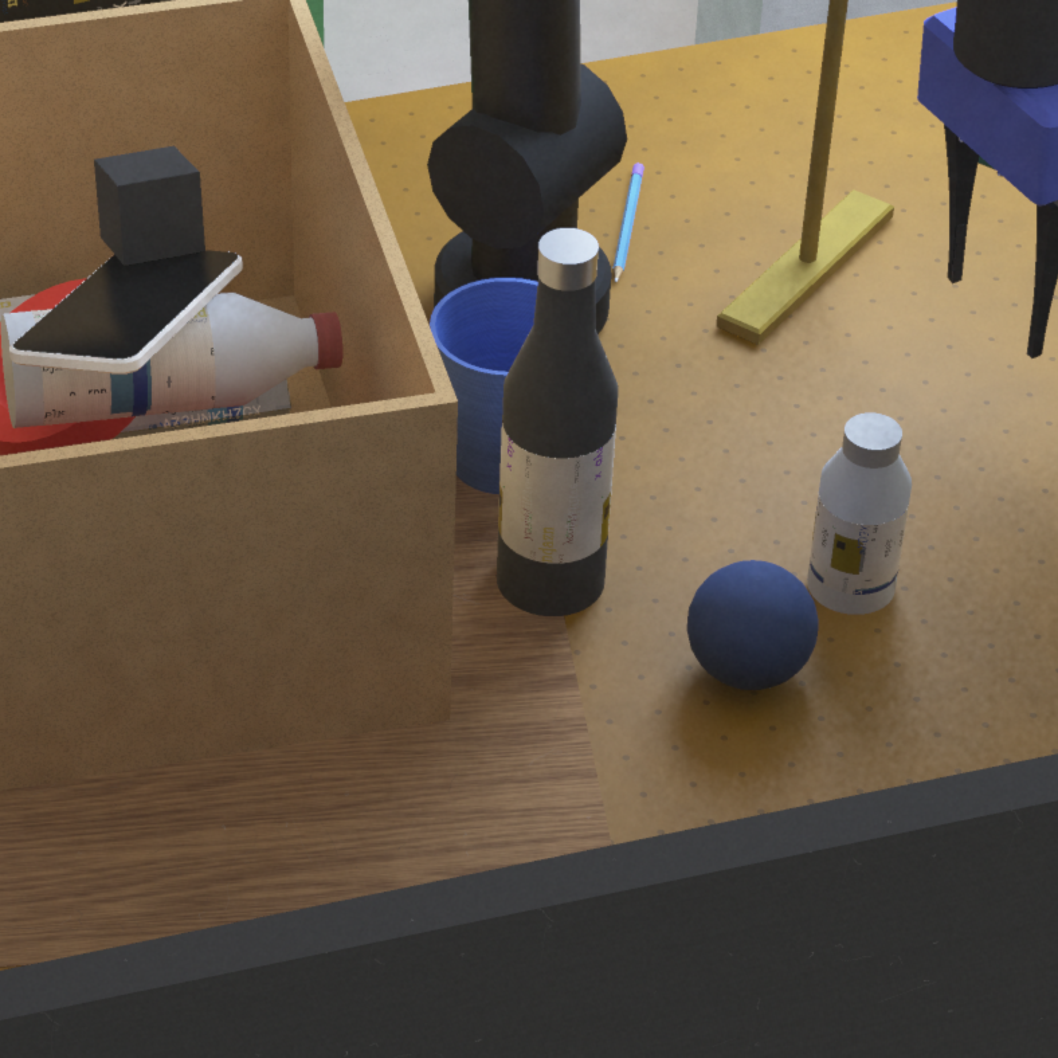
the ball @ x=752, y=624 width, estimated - 0.07 m
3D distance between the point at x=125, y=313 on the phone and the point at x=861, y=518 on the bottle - 0.41 m
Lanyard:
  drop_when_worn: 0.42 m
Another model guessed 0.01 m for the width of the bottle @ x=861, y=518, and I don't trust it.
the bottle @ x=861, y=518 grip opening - 0.05 m
